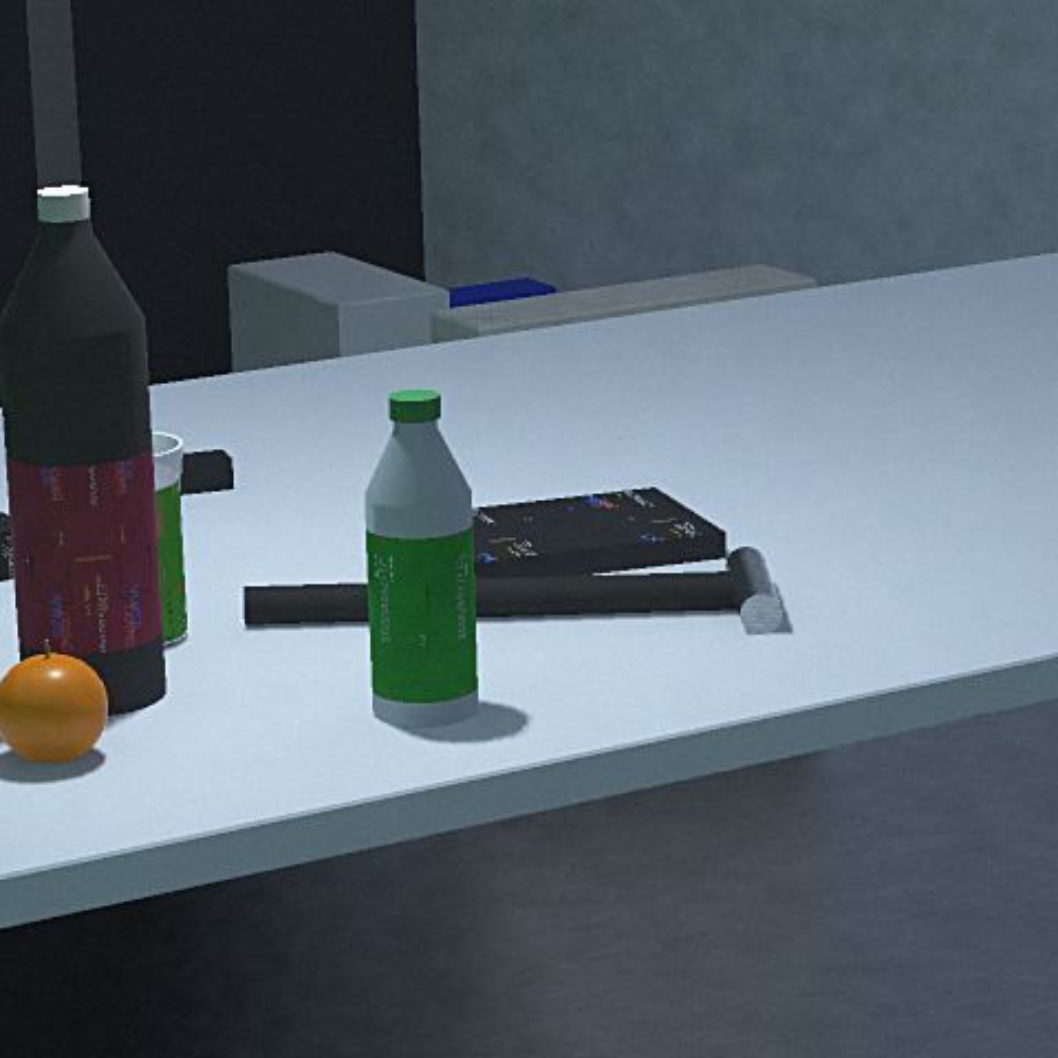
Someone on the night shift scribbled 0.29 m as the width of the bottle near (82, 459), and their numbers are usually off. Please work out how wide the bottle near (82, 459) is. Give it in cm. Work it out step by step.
Distance ≈ 197.0 cm
Opposite edges: (5, 457), (150, 447)
Size in pixels = √((150 - 5)² + (457 - 447)²) = 145 px
Focal length ≈ 3330 px
Real size = distance · size in pixels / focal length = 197.0 · 145 / 3330 = 8.6 cm
